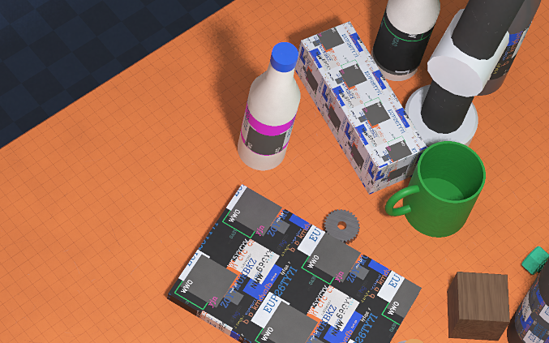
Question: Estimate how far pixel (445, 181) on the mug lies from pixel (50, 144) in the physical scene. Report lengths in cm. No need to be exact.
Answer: 49 centimetres or so.

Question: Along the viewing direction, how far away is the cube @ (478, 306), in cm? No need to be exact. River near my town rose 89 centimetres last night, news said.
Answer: 208 centimetres from the camera.

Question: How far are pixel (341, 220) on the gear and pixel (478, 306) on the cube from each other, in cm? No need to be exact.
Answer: I'd say 20 centimetres.

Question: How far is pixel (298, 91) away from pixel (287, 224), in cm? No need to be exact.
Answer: Roughly 17 centimetres.

